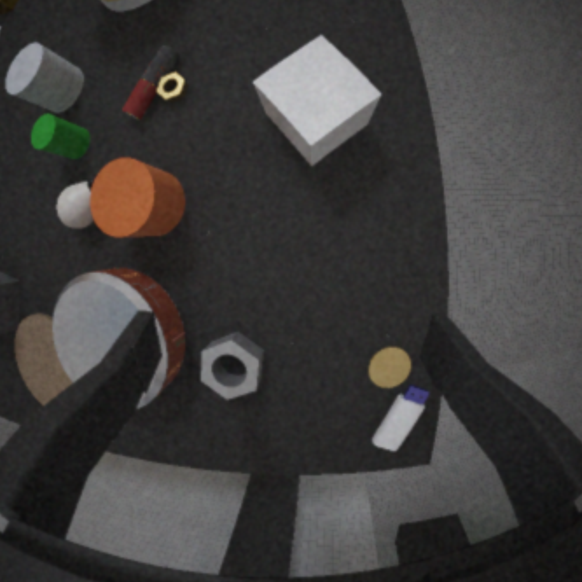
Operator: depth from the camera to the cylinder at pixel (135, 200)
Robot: 13.9 cm.
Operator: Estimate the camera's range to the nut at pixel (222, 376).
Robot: 18.4 cm.
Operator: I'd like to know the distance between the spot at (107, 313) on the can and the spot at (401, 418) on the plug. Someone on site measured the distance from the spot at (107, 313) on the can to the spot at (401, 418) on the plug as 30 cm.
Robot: 30 cm.
